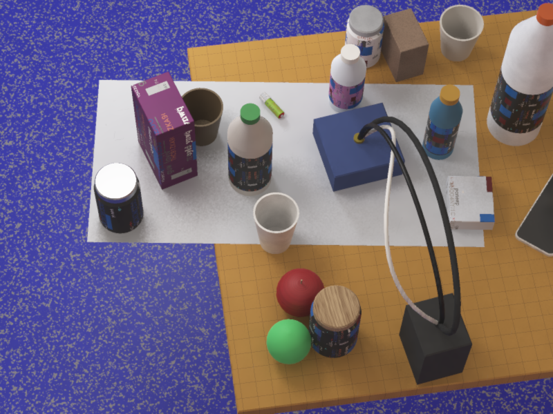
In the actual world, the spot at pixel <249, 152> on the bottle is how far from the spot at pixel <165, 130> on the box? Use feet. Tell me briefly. approx 0.4 ft
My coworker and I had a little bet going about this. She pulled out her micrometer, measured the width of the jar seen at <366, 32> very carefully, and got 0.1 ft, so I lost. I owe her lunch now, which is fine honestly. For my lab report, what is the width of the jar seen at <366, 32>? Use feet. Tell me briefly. 0.1 ft wide.
